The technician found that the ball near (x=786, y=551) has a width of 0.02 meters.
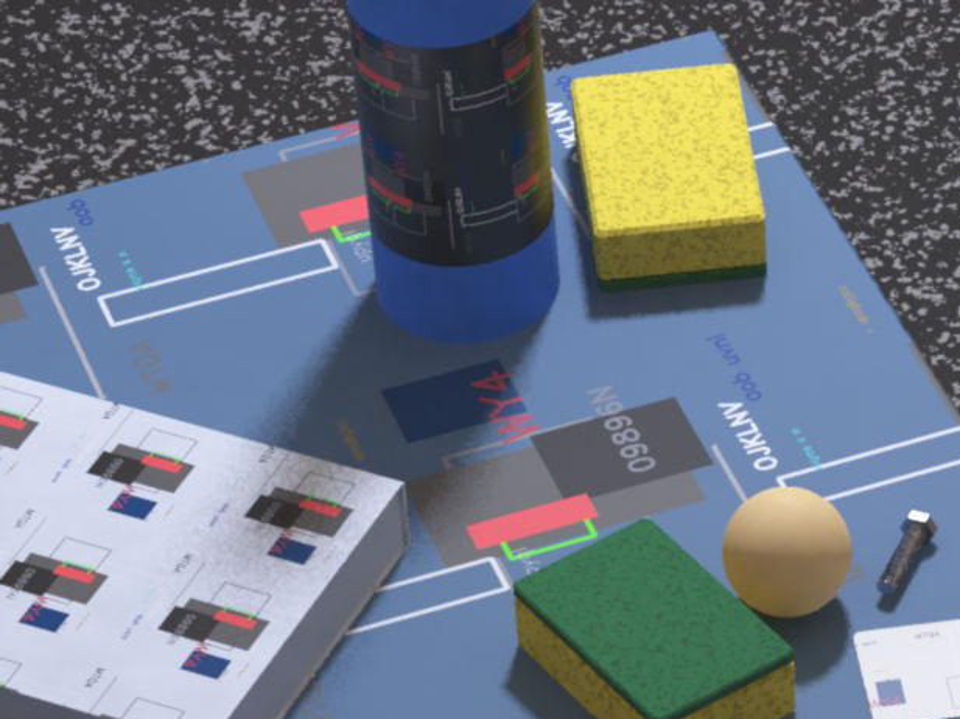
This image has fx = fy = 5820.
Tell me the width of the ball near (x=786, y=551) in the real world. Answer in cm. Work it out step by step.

True span ≈ 2.0 cm (as stated)
No estimate is needed, so the answer is 2.0 cm.
